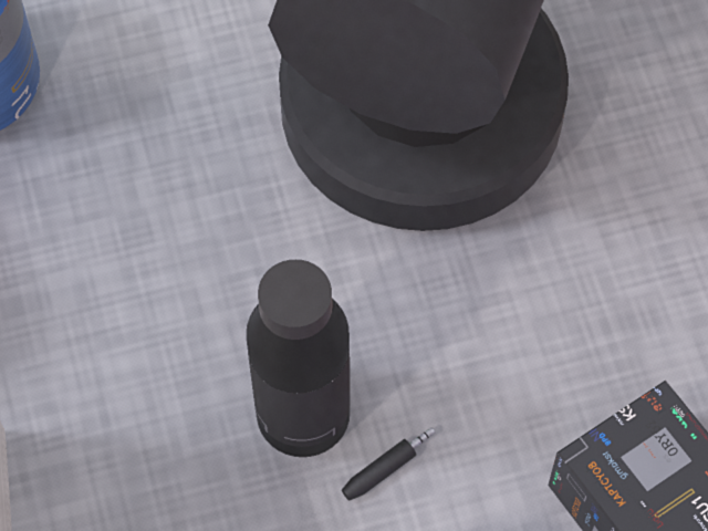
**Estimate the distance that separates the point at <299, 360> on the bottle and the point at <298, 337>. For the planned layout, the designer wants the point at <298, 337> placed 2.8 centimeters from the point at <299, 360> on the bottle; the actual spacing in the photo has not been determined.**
1.8 centimeters

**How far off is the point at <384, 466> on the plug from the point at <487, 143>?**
16.2 centimeters

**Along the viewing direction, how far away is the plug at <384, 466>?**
91.4 centimeters

